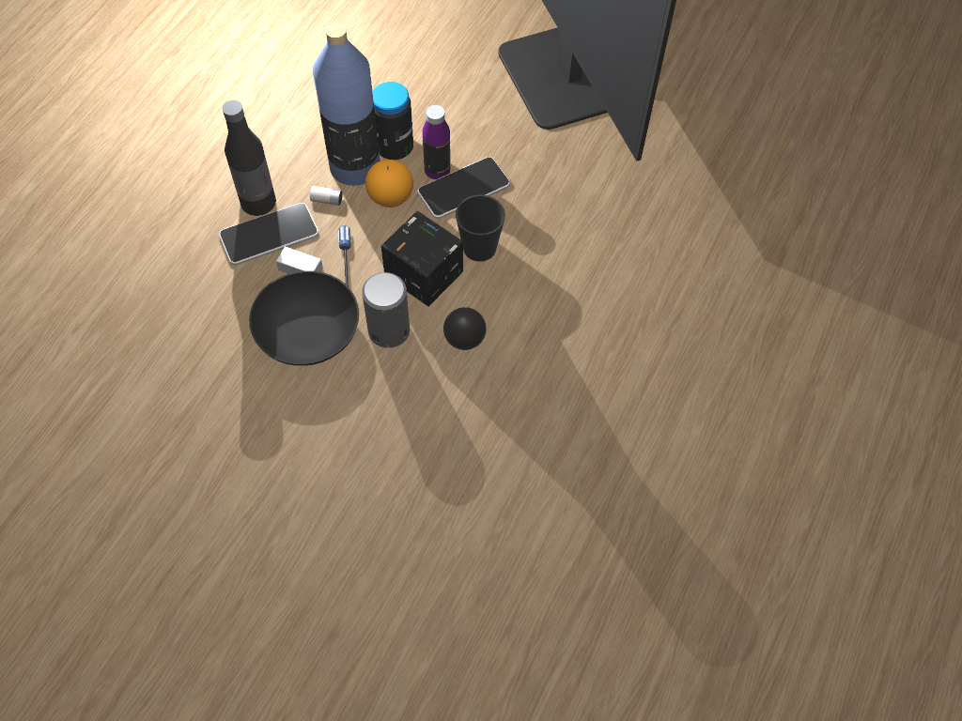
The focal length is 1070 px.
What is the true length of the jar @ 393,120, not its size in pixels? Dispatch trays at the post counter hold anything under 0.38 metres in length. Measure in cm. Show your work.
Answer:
Distance from the camera: about 180.0 cm
Endpoints: (389, 81), (398, 159)
Apparent span = sqrt((398 - 389)^2 + (159 - 81)^2) = 79 px
Real span = distance from the camera * apparent span / focal length = 180.0 * 79 / 1070 = 13.3 cm
